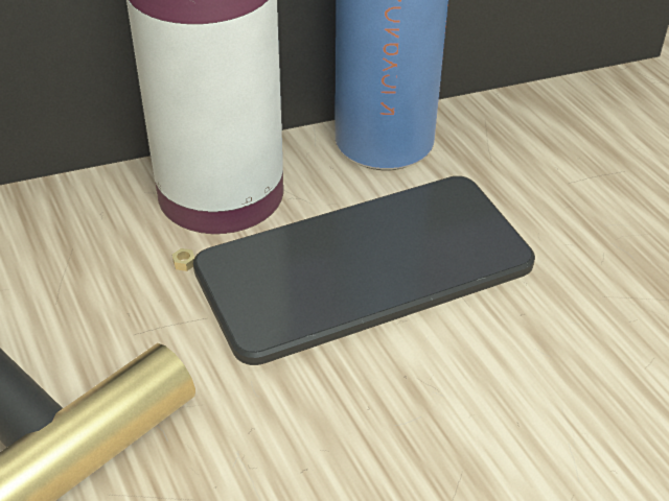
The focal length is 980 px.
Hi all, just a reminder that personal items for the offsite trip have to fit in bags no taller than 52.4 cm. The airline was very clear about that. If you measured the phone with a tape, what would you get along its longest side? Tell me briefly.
Maybe 14.9 cm.
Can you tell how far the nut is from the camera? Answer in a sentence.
Its depth is about 46.1 cm.
